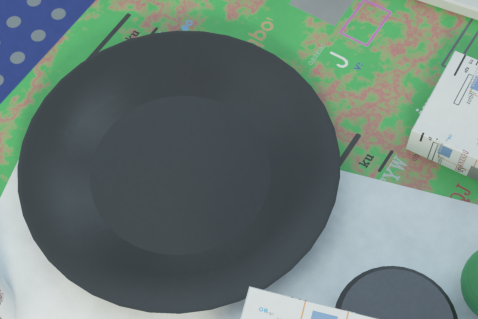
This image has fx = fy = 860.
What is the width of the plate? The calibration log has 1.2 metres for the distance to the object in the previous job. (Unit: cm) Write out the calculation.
Depth ~ 65.4 cm
Edge pixels: (17, 172), (339, 172)
Size in pixels = 339 - 17 = 322 px
Real size = depth * size in pixels / focal length = 65.4 * 322 / 860 = 24.5 cm
